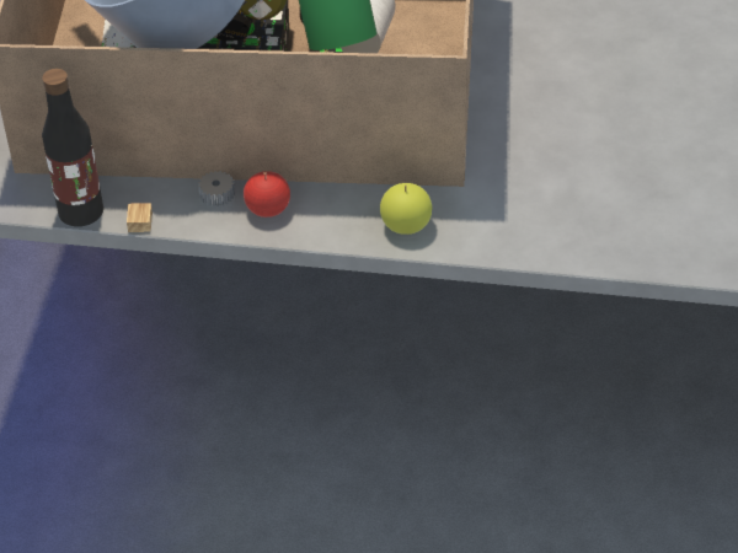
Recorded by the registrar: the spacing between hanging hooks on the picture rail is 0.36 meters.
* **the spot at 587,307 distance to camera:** 3.31 meters
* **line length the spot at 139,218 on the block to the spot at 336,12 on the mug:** 0.36 meters
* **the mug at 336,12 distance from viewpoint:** 2.38 meters
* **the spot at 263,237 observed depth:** 2.42 meters
